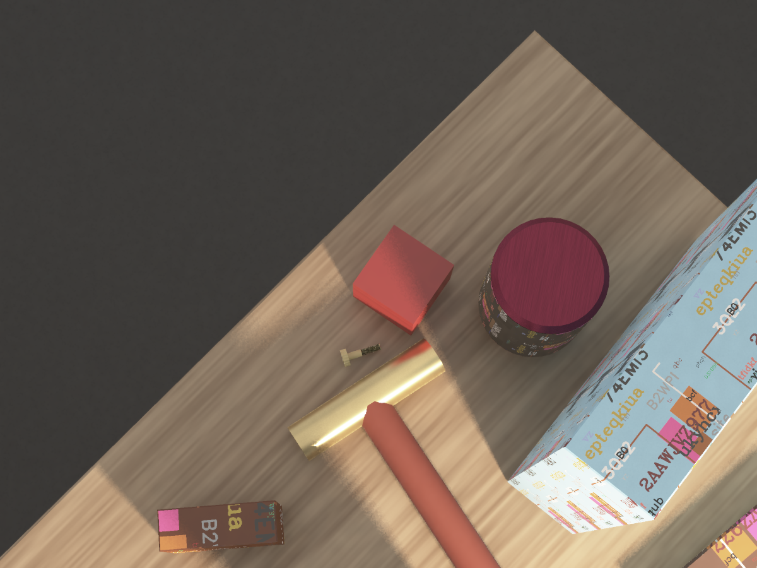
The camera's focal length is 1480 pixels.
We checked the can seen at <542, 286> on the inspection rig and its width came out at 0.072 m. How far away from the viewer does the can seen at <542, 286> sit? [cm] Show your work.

Physical size = 7.2 cm (given)
Endpoints: (491, 262), (595, 314)
Size in pixels = √((595 - 491)² + (314 - 262)²) = 116 px
Depth = focal length × physical size / size in pixels = 1480 × 7.2 / 116 = 91.9 cm
